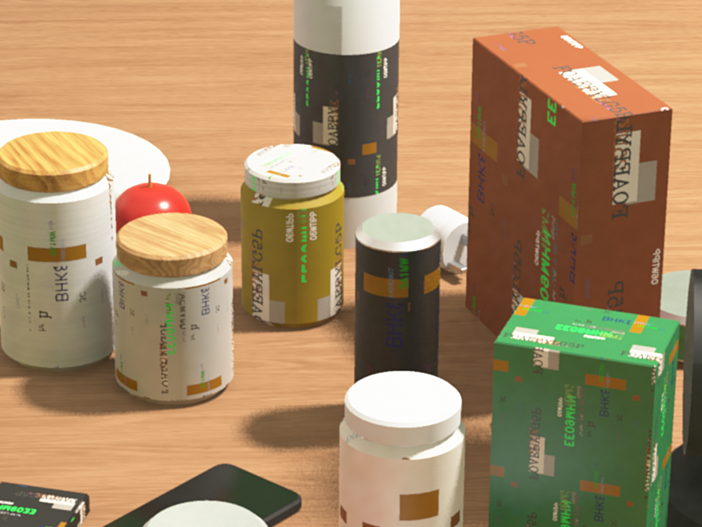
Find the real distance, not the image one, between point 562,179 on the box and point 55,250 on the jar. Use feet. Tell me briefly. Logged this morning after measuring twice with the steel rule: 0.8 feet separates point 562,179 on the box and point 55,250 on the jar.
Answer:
I get 0.8 feet.
